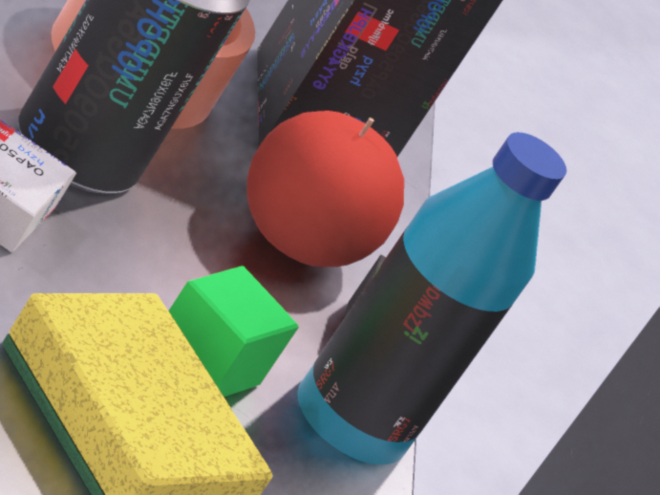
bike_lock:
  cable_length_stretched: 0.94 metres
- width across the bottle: 0.06 metres
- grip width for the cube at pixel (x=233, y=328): 0.04 metres
